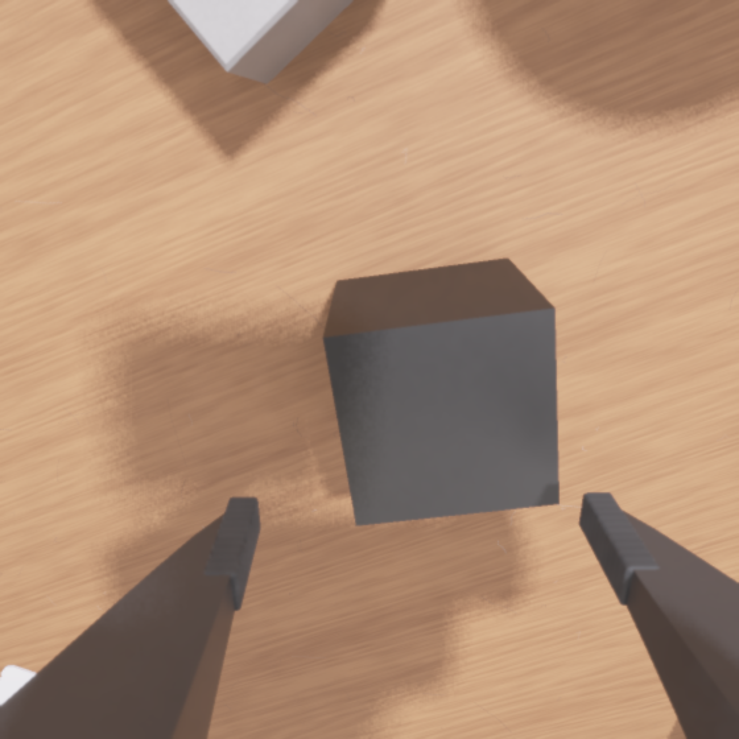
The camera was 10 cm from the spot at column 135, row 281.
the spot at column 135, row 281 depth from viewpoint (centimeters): 10
